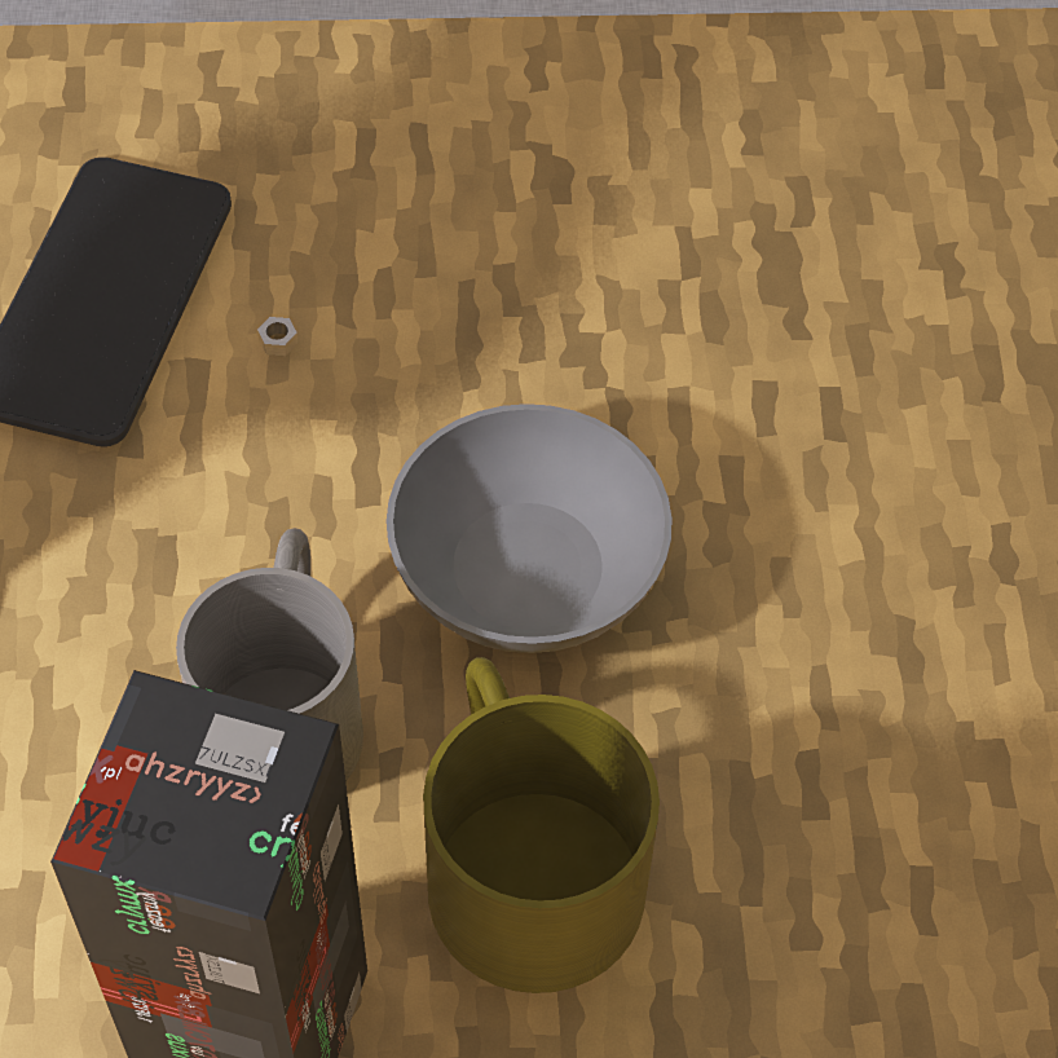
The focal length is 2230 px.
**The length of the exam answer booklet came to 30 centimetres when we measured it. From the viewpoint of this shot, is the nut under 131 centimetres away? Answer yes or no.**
Yes

